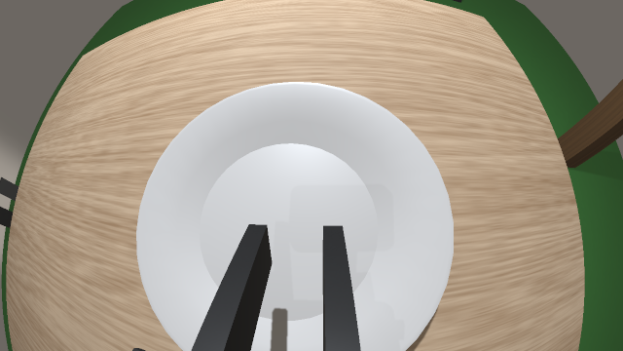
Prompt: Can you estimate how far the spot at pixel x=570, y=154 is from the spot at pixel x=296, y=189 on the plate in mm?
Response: 2105mm

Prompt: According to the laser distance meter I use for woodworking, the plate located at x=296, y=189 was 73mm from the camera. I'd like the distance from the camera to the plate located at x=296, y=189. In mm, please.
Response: 73mm

